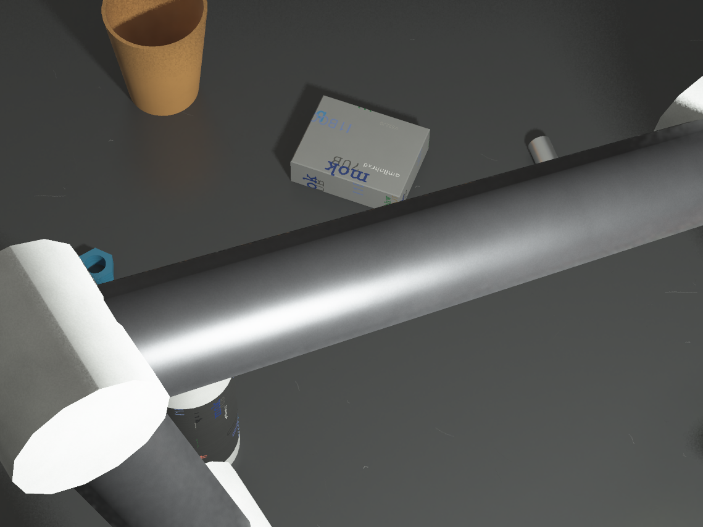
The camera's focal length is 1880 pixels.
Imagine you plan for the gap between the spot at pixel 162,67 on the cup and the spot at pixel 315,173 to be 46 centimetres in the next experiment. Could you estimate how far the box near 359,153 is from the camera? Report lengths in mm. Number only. 1475
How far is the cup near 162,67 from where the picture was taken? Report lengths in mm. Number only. 1458
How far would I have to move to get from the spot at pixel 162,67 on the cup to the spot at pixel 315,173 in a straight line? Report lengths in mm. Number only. 145
